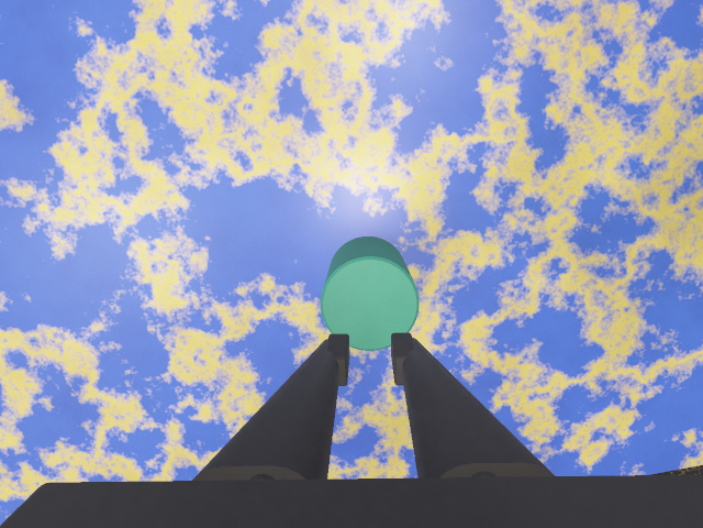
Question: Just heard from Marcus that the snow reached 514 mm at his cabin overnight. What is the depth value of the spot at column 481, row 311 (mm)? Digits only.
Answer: 295

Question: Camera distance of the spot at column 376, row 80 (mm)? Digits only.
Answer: 264

